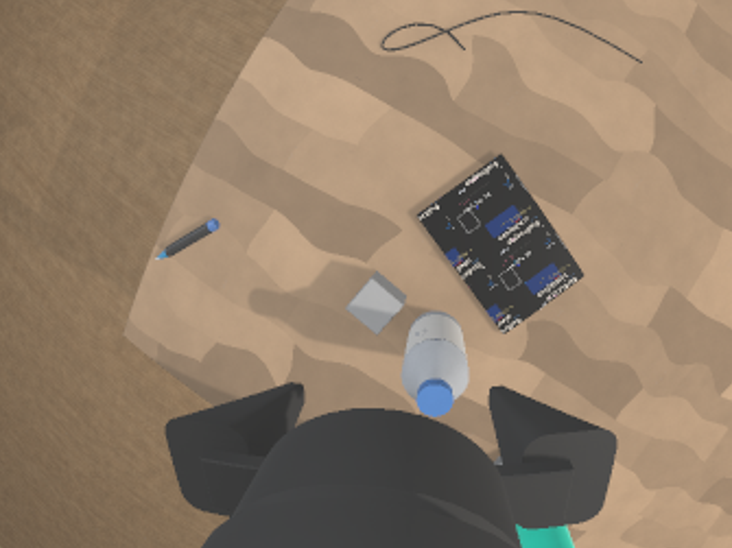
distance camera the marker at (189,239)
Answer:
520 mm
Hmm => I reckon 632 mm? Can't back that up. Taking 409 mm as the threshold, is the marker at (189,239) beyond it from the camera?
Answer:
Yes
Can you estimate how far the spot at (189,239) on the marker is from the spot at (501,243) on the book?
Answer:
378 mm
